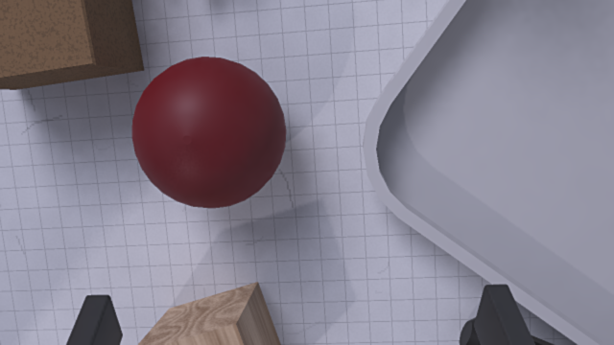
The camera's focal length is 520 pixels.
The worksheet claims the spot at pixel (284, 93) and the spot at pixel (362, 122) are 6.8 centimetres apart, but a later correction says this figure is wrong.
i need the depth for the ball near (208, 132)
The ball near (208, 132) has a depth from the camera of 17 centimetres.
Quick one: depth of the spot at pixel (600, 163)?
Seen from the camera, the spot at pixel (600, 163) lies at a depth of 21.1 centimetres.
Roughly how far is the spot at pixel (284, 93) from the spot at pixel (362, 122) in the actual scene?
The Euclidean distance from the spot at pixel (284, 93) to the spot at pixel (362, 122) measures 3.5 centimetres.
